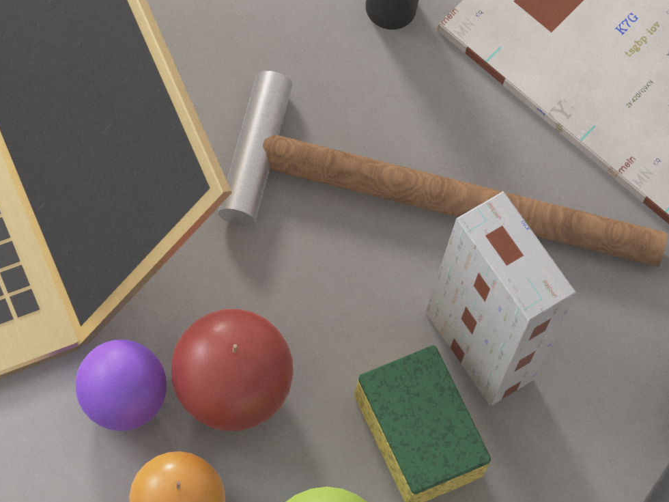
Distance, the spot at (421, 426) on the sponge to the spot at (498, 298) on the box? about 13 cm
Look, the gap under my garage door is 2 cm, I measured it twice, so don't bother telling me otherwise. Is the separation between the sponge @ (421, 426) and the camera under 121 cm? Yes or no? no
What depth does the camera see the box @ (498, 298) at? about 149 cm
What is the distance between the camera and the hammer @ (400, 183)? about 165 cm
